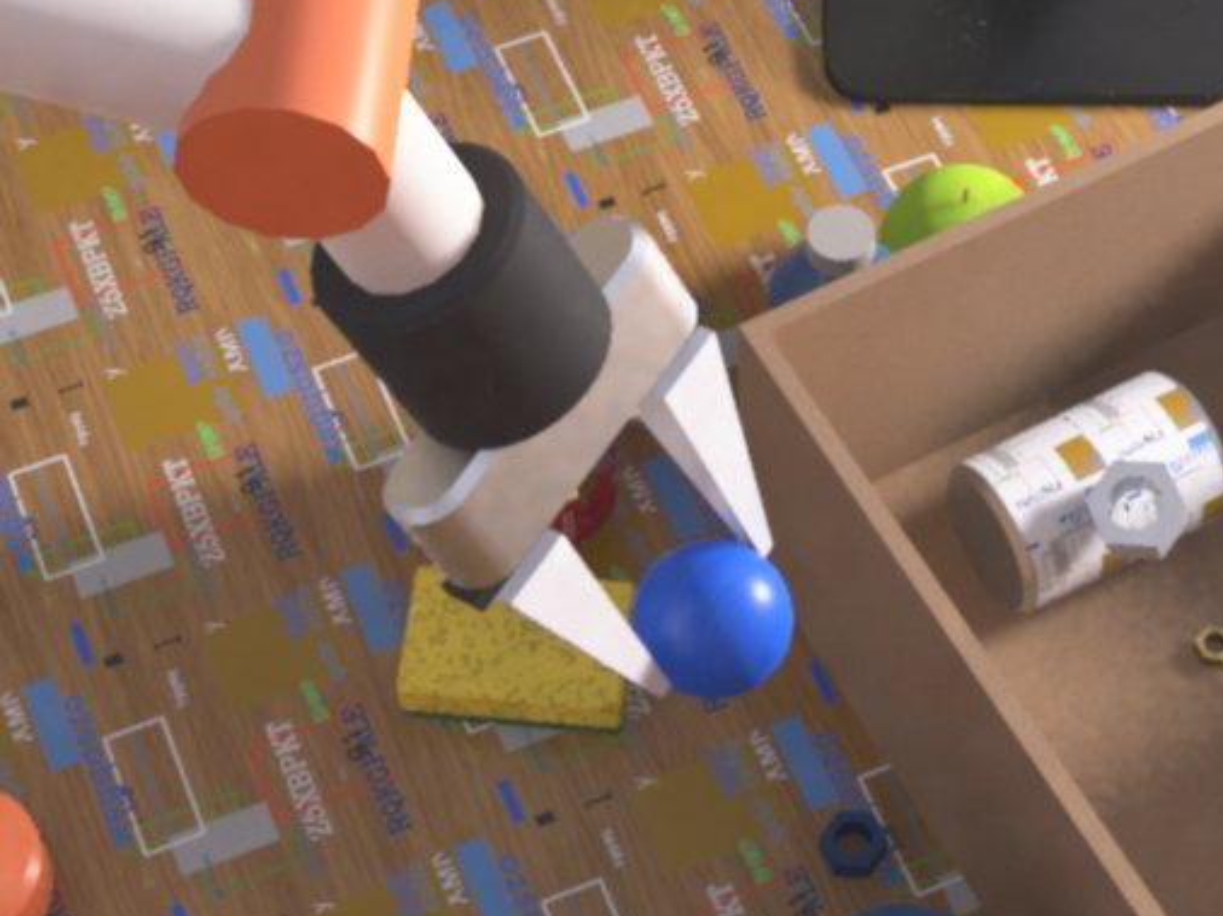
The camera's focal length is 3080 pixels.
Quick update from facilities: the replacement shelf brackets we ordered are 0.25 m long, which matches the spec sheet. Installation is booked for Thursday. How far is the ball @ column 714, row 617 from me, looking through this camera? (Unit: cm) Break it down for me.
Physical span ≈ 5.2 cm
Endpoints: (654, 658), (777, 574)
Span in pixels = √((777 − 654)² + (658 − 574)²) = 149 px
Depth = focal length × physical span / span in pixels = 3080 × 5.2 / 149 = 107.5 cm
